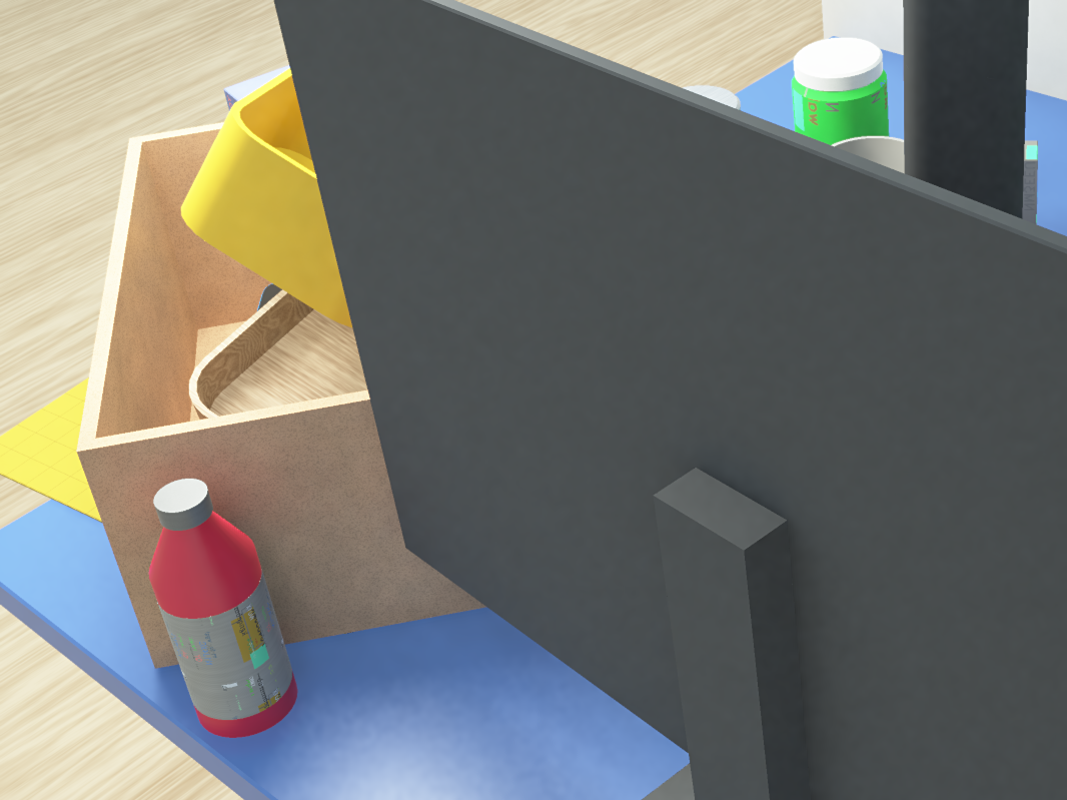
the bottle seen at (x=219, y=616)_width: 5.9cm.
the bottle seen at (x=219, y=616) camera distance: 104cm.
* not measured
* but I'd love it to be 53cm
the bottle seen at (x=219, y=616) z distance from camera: 104cm.
